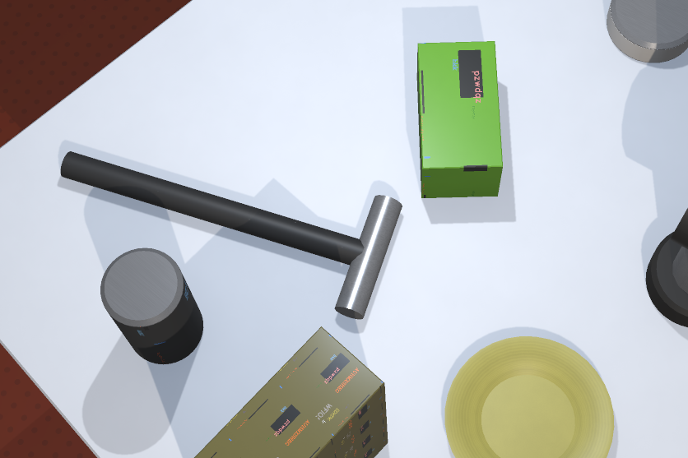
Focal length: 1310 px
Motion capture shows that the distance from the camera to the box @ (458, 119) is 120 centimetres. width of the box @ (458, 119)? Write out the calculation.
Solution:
Distance = 120.0 cm (from the question)
Endpoints: (419, 121), (499, 118)
Size in pixels = sqrt((499 - 419)^2 + (121 - 118)^2) = 80 px
Actual size = distance * size in pixels / focal length = 120.0 * 80 / 1310 = 7.3 cm
